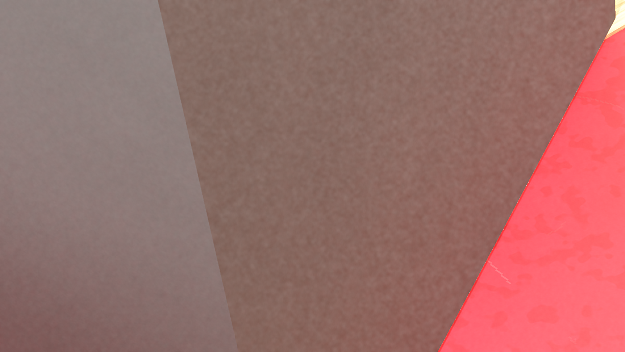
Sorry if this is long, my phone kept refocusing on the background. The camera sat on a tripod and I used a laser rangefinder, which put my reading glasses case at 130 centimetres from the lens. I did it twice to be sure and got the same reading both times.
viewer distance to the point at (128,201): 35.4 centimetres
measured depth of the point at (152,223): 35.5 centimetres
